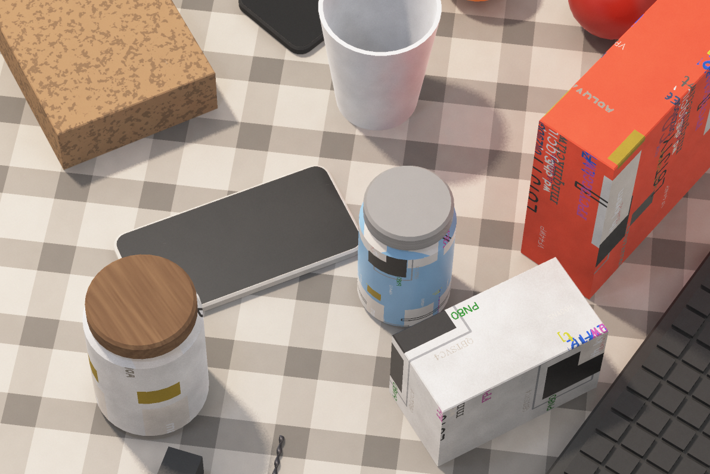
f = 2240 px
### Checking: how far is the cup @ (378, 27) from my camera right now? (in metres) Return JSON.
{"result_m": 1.58}

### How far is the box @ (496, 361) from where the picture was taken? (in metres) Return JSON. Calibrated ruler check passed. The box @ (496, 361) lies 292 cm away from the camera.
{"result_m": 2.92}

